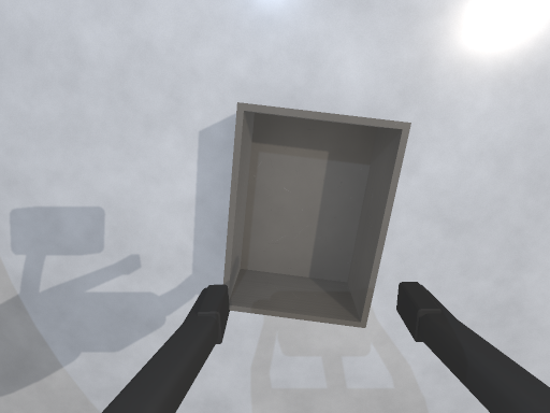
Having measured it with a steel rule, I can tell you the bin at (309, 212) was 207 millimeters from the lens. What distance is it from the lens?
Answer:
207 millimeters.
